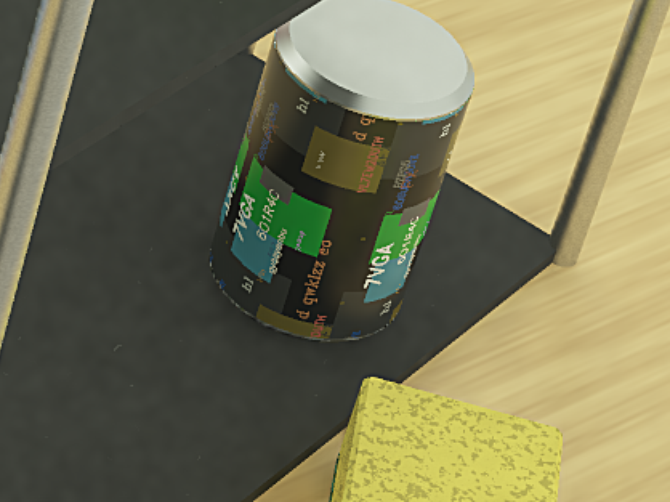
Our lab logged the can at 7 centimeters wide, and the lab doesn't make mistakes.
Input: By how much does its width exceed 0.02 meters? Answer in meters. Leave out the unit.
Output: 0.05
